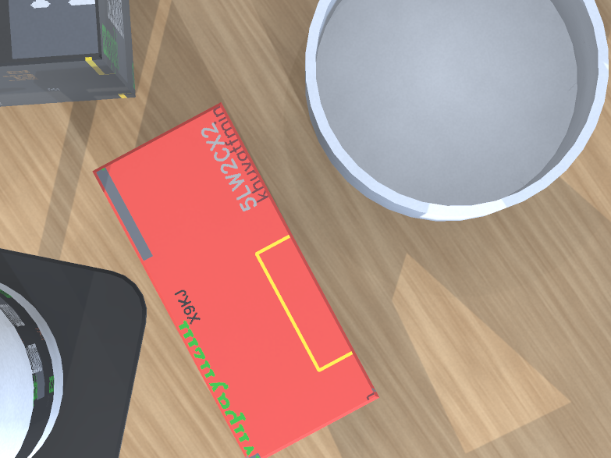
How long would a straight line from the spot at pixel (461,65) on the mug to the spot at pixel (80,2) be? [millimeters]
~223 mm

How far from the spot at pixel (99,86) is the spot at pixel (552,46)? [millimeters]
~156 mm

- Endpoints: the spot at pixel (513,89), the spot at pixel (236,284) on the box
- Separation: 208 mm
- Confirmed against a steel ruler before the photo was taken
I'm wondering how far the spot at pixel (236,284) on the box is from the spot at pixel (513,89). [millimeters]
I get 208 mm.

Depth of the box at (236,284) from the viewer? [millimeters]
992 mm.

